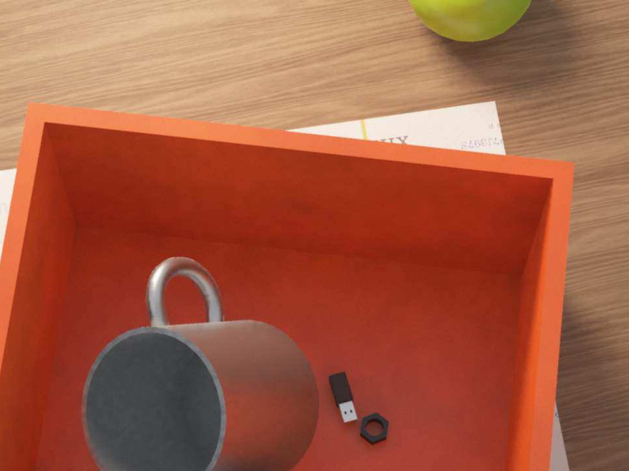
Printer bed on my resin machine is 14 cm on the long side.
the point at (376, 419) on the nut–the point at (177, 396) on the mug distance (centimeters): 13.7
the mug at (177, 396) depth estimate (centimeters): 115.3
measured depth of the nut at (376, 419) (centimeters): 122.5
